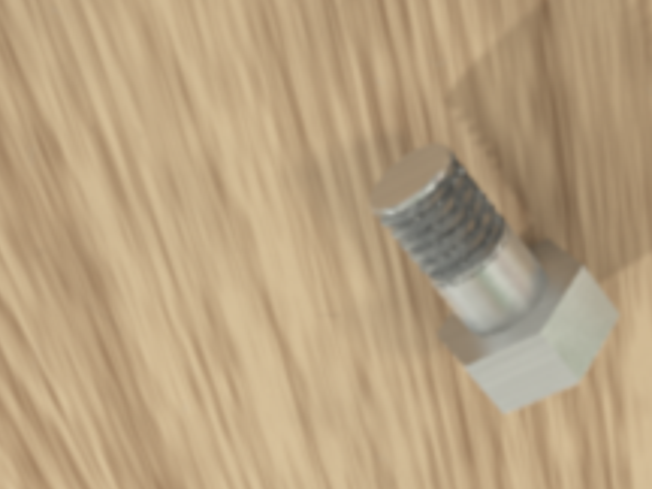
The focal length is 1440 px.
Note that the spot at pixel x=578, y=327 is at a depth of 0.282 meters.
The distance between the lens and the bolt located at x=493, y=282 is 0.279 meters.
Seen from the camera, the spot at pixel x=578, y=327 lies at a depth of 0.282 meters.
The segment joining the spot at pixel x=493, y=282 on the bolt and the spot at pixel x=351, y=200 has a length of 0.04 meters.
